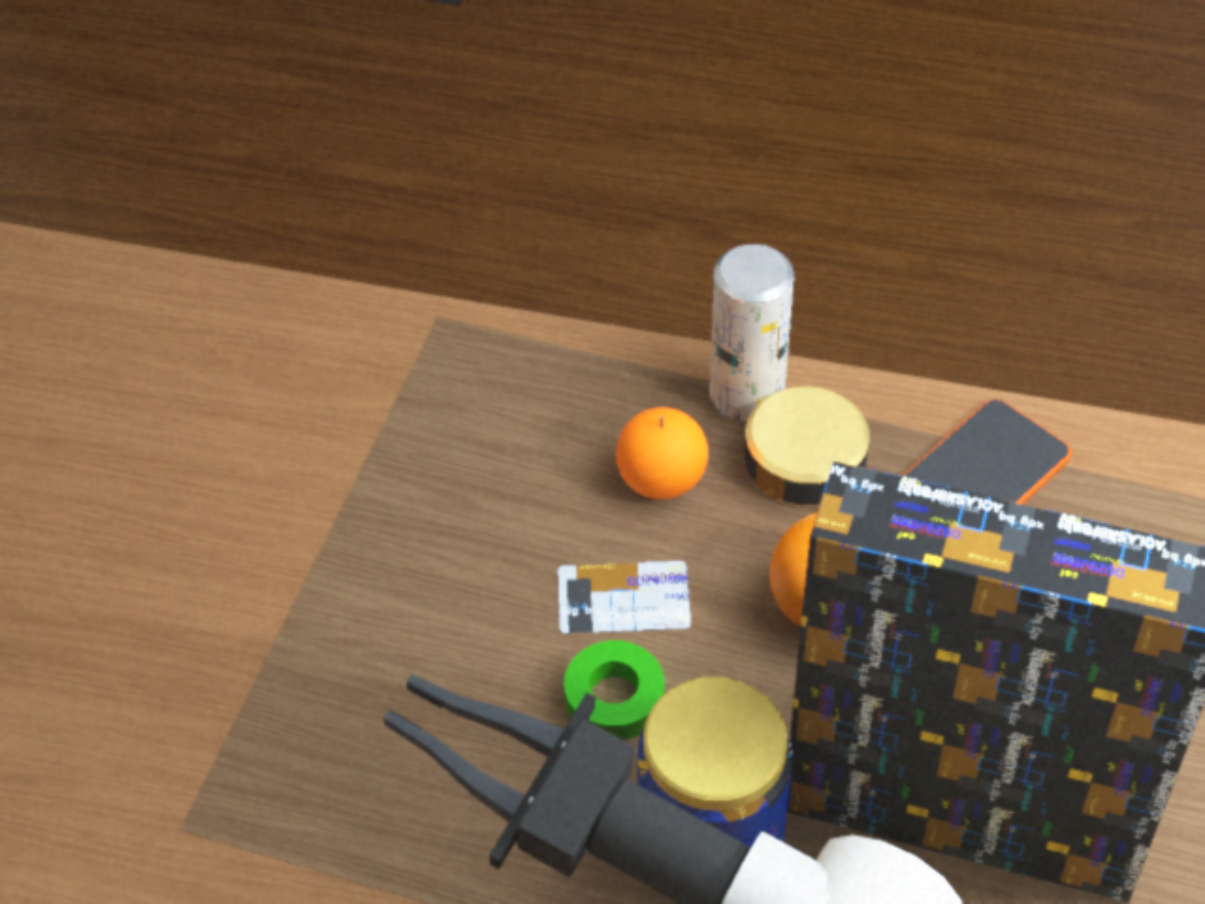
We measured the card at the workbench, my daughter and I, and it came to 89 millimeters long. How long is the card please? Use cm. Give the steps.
Real size = 8.9 cm, as given
There's nothing to calculate: the length is 8.9 cm.
